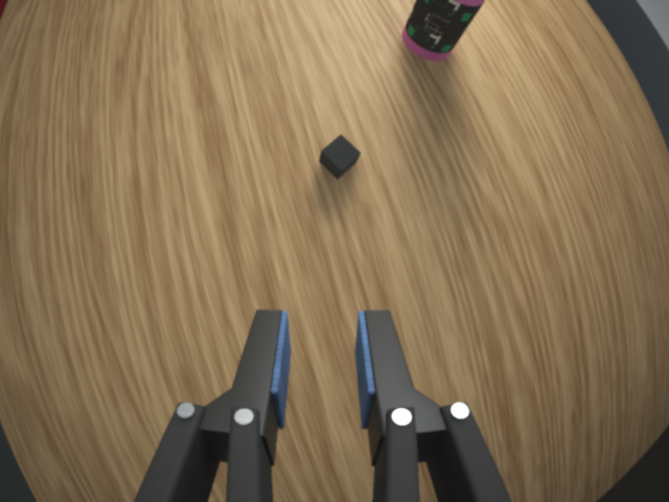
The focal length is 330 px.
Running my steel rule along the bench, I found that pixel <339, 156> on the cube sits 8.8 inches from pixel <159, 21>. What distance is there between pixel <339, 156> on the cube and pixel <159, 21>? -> 8.8 inches
